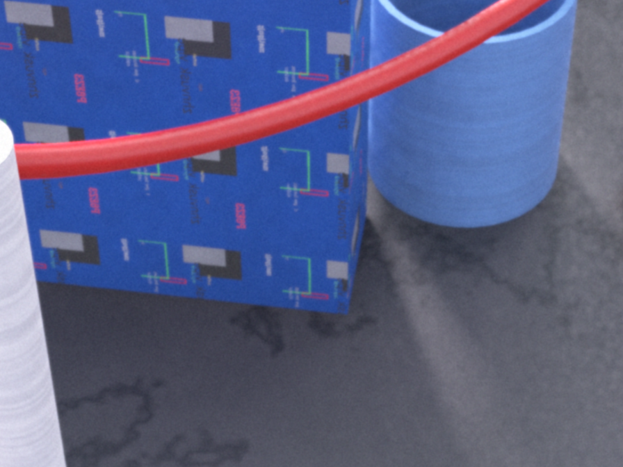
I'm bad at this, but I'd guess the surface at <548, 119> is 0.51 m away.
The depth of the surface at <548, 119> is 0.713 m.
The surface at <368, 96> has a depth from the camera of 0.511 m.
